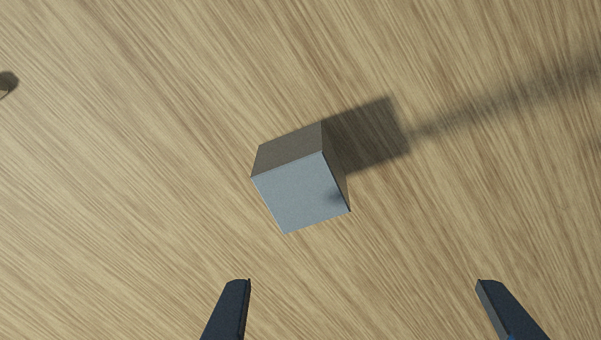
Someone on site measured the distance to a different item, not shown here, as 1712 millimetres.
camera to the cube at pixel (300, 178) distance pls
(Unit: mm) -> 150 millimetres
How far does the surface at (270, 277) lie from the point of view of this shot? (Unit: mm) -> 216 millimetres
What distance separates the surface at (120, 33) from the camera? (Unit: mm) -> 155 millimetres
